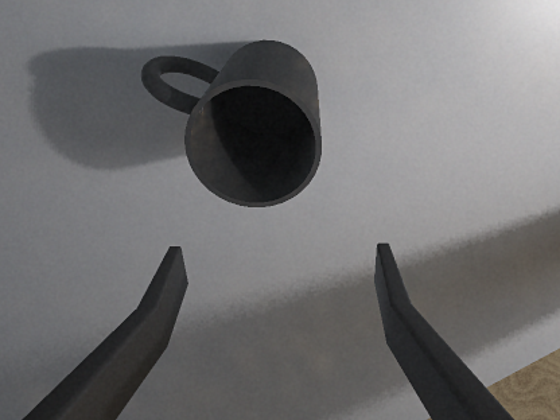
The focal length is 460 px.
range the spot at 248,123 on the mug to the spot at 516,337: 12.7 inches
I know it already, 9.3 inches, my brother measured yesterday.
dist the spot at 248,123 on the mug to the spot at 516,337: 9.3 inches
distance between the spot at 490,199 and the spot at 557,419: 6 inches
